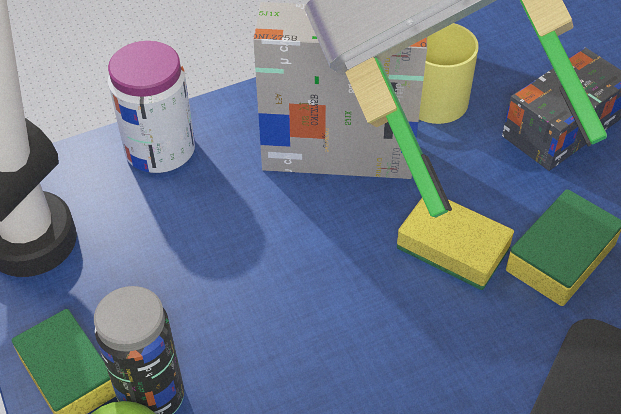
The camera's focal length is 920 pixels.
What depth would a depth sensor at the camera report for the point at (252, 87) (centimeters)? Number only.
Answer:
112.2
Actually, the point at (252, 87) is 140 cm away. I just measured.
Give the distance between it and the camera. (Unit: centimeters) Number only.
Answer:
140
